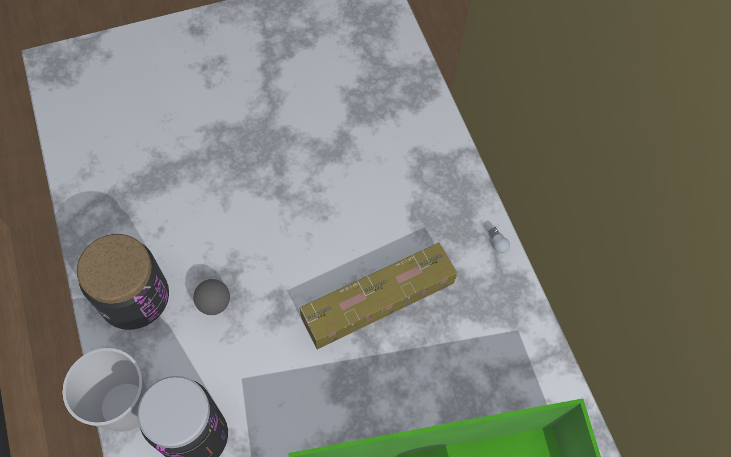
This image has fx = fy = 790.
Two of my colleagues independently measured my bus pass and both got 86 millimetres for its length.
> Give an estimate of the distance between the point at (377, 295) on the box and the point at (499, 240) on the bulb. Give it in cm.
17.4 cm
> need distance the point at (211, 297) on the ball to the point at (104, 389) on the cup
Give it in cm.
15.7 cm
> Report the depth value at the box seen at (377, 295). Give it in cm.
92.3 cm
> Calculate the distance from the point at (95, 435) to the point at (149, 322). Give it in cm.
68.5 cm
